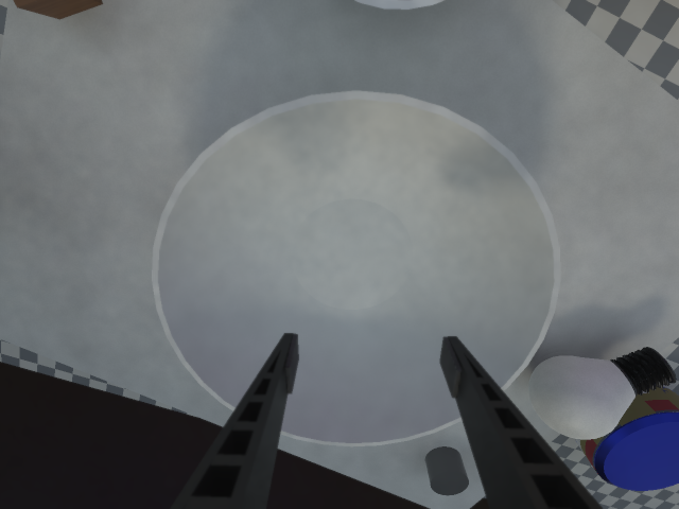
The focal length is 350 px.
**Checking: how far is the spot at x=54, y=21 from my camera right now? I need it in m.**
roughly 0.181 m

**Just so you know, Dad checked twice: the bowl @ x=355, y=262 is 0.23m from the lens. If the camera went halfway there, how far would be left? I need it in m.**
0.115 m

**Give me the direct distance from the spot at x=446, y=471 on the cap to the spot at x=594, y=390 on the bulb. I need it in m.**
roughly 0.137 m

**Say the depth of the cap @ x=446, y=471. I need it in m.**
roughly 0.287 m

